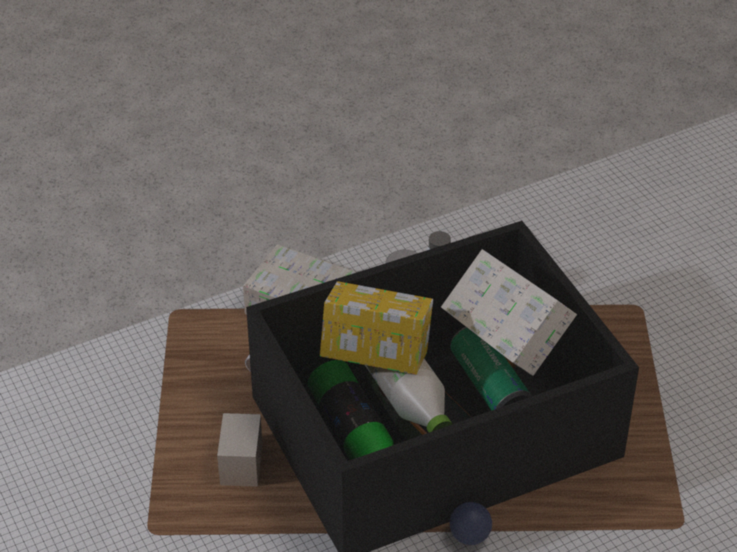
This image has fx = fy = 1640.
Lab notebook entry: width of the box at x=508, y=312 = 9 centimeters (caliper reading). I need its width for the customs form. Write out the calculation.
Real span ≈ 9.0 cm (your figure)
There's nothing to calculate: the width is 9.0 cm.
